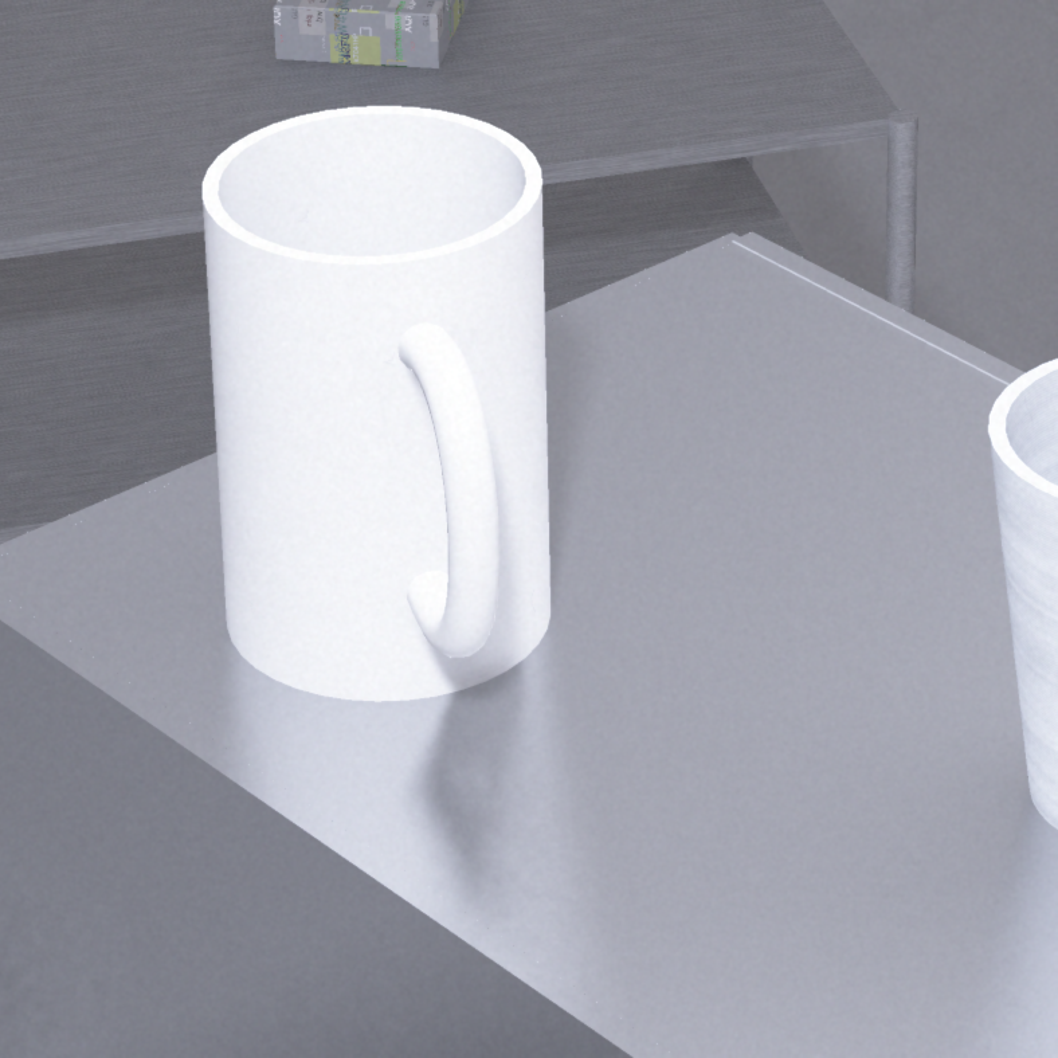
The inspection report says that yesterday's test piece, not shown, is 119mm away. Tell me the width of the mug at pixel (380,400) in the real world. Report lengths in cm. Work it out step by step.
Depth ≈ 108.7 cm
Opposite edges: (215, 407), (545, 400)
Apparent size = √((545 − 215)² + (407 − 400)²) = 330 px
Focal length ≈ 5460 px
True size = depth × apparent size ÷ focal length = 108.7 × 330 ÷ 5460 = 6.6 cm
